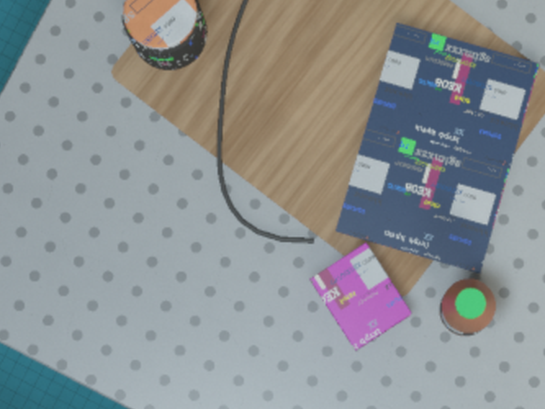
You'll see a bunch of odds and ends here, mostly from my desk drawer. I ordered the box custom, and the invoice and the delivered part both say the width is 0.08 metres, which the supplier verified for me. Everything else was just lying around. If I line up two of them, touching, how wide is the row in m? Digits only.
0.16
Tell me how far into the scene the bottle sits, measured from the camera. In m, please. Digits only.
2.72
